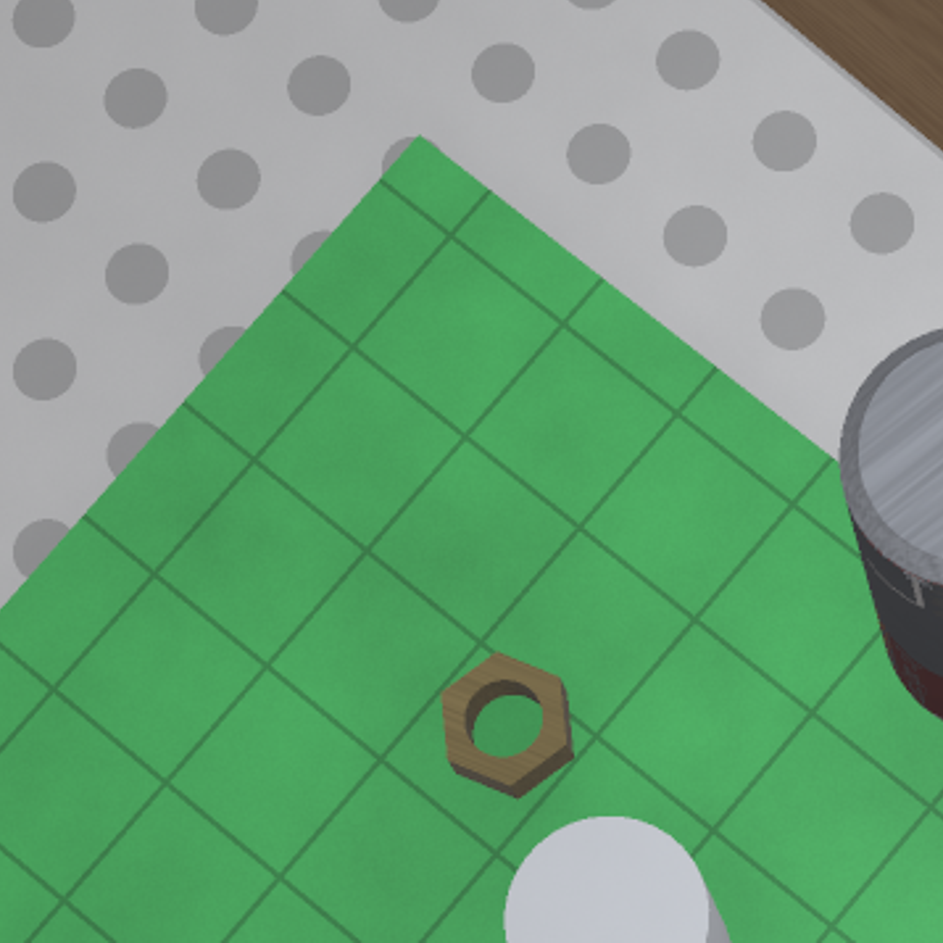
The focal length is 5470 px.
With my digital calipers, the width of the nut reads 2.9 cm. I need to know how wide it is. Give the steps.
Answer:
True size = 2.9 cm (as stated)
Answer: 2.9 cm
